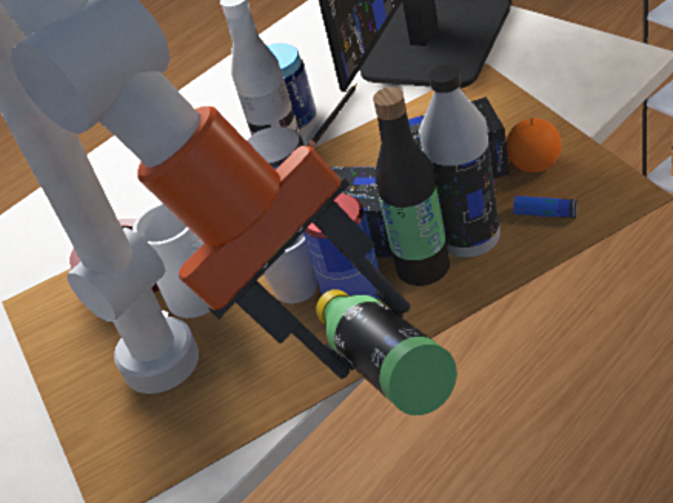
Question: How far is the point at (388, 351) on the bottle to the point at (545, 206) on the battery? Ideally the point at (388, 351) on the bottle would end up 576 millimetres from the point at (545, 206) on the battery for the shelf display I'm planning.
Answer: around 492 millimetres

